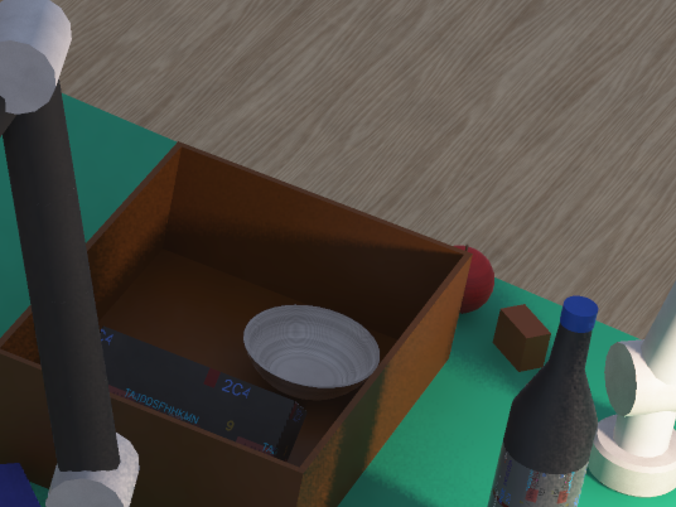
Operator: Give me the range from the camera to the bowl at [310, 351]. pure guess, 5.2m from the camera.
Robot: 4.64m
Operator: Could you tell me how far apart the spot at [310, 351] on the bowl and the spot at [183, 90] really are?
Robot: 2.1m
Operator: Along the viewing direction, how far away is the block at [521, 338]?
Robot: 4.67m
